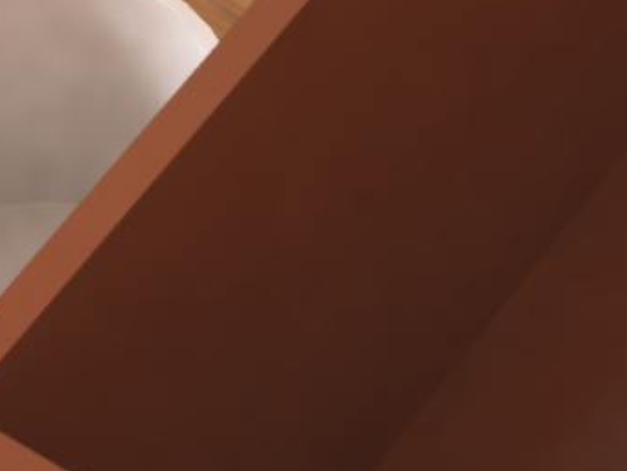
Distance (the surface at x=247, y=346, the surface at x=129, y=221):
3.1 inches
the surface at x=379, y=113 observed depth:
31.7 inches
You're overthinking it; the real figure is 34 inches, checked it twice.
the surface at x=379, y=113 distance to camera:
34 inches
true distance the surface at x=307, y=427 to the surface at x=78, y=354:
5.1 inches
